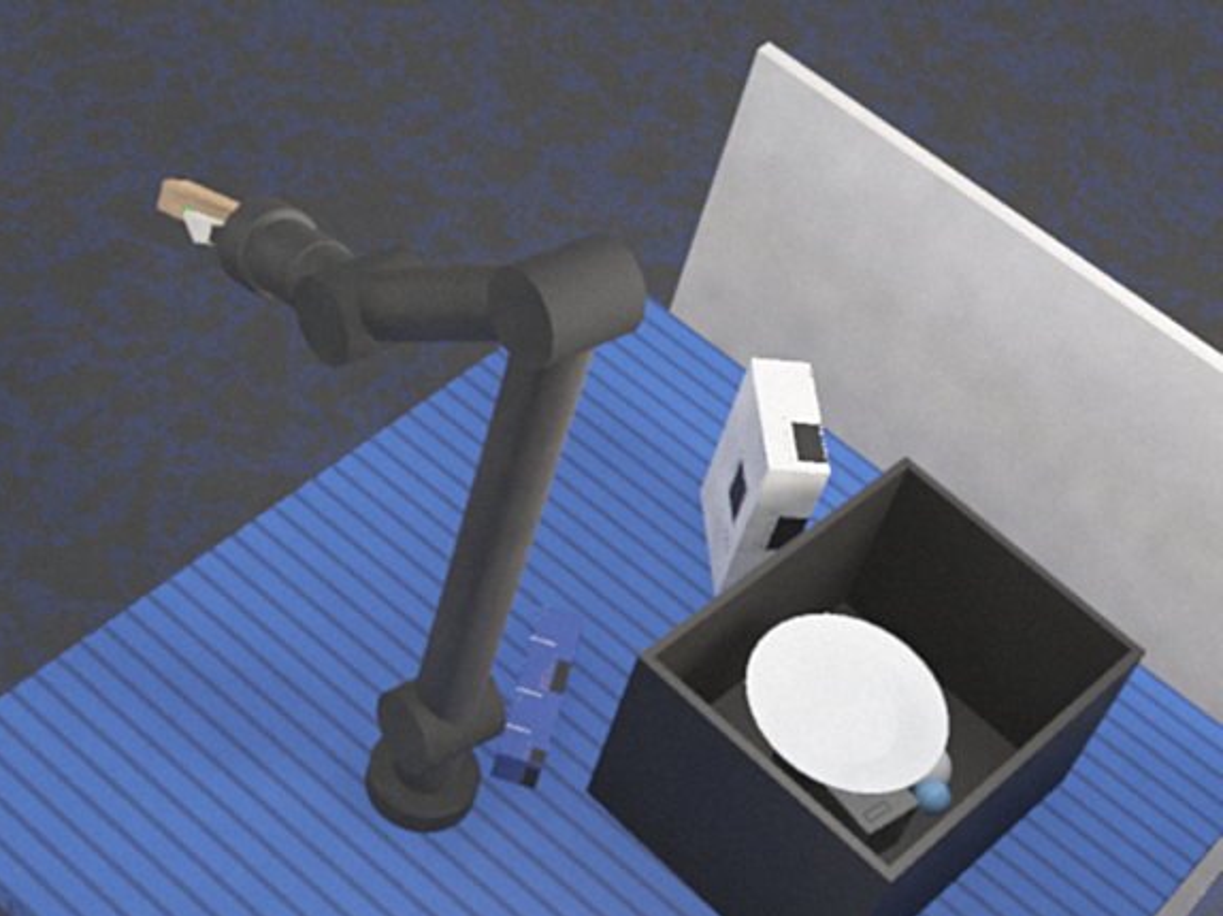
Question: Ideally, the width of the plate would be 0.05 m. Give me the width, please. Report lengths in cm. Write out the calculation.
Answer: Depth ≈ 227.3 cm
Opposite edges: (752, 656), (941, 750)
Span in pixels = √((941 - 752)² + (750 - 656)²) = 211 px
Focal length ≈ 2470 px
Real span = depth × span in pixels / focal length = 227.3 × 211 / 2470 = 19.4 cm
